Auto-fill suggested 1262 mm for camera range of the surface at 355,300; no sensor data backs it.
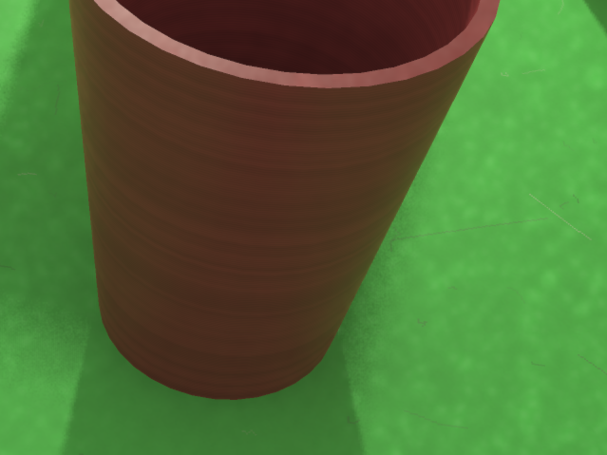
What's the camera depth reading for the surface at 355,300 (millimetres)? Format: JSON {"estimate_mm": 269}
